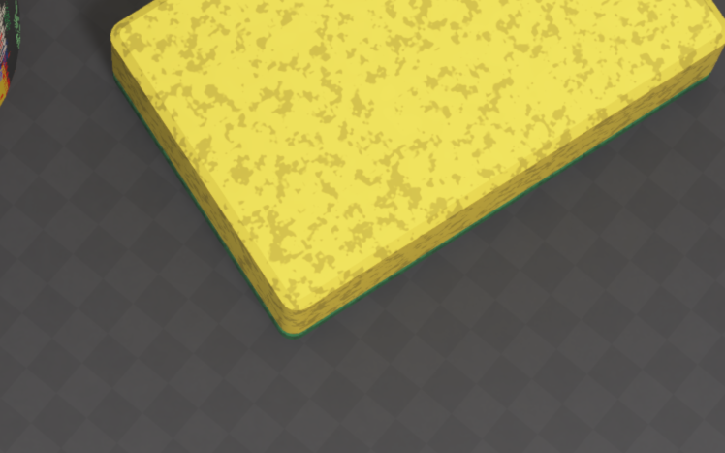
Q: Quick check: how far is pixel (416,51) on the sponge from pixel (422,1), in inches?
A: Approx. 0.4 inches.
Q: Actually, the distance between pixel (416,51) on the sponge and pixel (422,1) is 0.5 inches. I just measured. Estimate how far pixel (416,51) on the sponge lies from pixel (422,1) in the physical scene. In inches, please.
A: 0.5 inches.
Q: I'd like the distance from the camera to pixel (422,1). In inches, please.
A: Approx. 39.5 inches.
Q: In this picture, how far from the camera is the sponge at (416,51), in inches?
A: Approx. 39.4 inches.
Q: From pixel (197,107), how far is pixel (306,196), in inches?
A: Approx. 1.3 inches.
